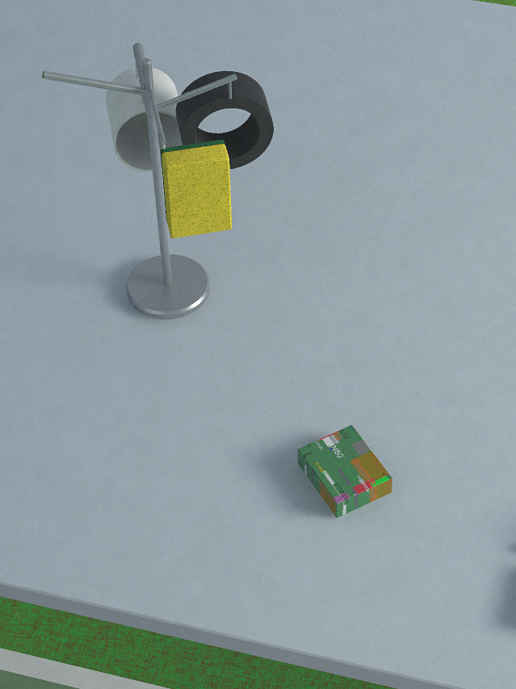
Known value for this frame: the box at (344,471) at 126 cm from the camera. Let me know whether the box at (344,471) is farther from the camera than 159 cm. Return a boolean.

false

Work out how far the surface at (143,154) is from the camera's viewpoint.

138 cm

